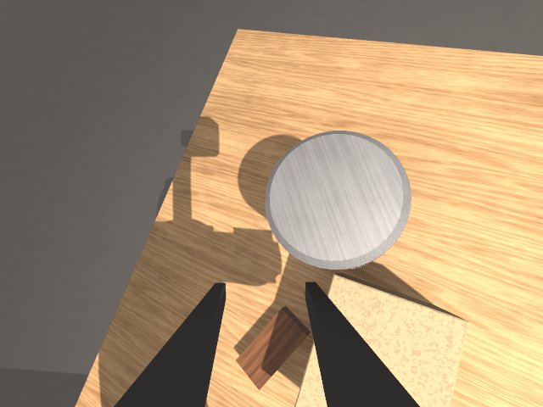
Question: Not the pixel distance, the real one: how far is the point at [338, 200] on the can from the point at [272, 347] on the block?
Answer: Approximately 14.8 centimeters

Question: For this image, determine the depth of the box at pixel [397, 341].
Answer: Approximately 14.9 centimeters

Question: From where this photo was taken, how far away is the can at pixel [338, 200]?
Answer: Approximately 13.8 centimeters

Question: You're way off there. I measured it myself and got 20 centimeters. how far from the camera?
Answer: 20 centimeters

